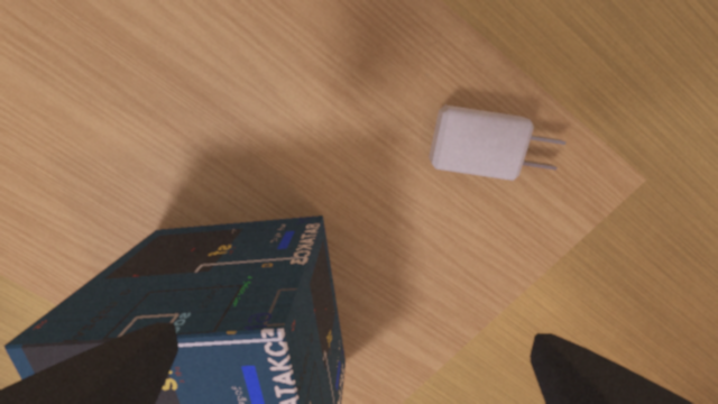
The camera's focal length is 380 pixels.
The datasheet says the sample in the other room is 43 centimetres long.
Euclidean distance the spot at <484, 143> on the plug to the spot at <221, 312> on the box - 13 centimetres
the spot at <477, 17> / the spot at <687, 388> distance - 27 centimetres
